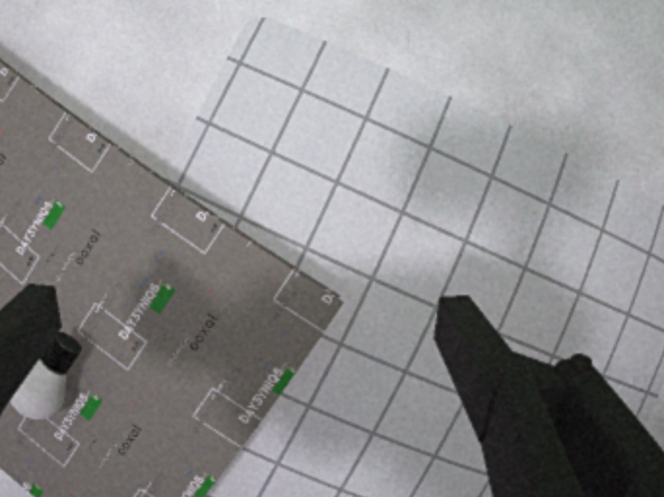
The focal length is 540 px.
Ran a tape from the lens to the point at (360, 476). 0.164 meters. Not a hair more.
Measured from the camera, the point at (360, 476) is 0.164 meters away.
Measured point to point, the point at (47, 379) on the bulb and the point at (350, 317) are 0.089 meters apart.
